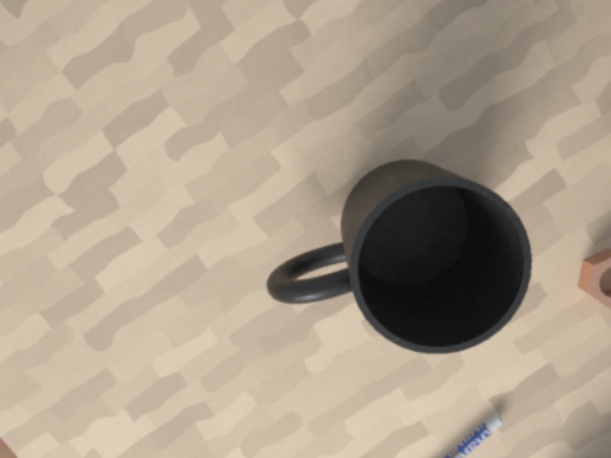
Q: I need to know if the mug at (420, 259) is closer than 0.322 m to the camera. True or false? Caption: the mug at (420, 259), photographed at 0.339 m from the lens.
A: False.
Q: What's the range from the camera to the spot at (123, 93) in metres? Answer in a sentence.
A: It's 0.33 m away.
